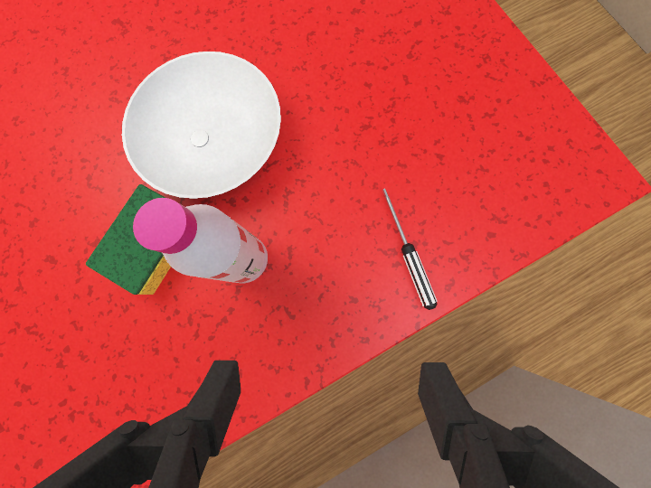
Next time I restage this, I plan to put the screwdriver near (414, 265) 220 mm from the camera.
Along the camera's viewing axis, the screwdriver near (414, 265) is 291 mm out.
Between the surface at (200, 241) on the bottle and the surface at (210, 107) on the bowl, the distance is 226 mm.
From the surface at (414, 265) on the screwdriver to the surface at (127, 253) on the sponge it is 277 mm.
